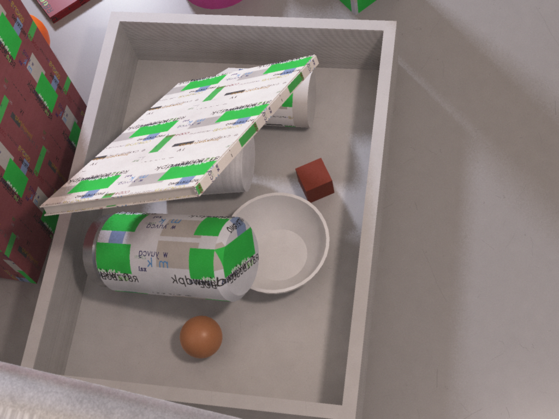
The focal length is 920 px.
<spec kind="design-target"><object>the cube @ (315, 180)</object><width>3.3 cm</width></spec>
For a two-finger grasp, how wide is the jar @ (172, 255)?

7.4 cm

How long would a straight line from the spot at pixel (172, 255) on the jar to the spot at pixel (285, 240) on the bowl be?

14.2 cm

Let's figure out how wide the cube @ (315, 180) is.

3 cm

